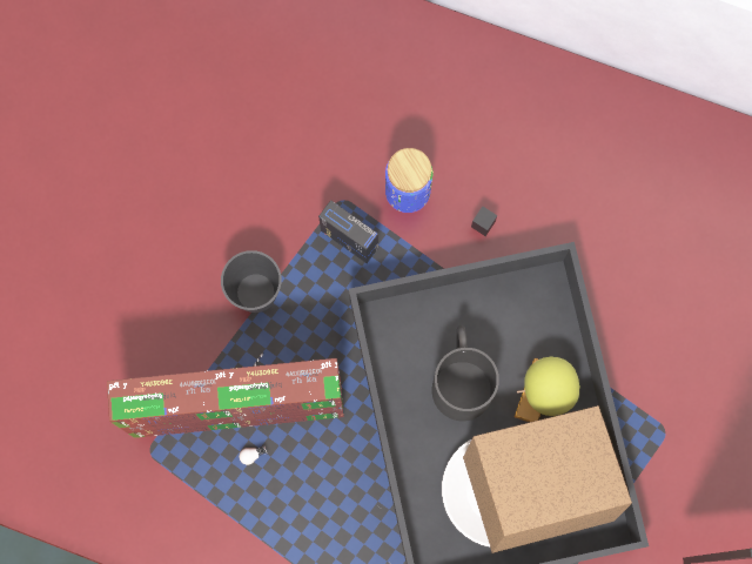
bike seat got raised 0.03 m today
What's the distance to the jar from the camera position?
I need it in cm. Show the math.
Actual span ~ 5.9 cm
Edge pixels: (385, 180), (431, 180)
Span in pixels = 431 - 385 = 46 px
Focal length ~ 1540 px
Distance from the camera = focal length * actual span / span in pixels = 1540 * 5.9 / 46 = 197.5 cm
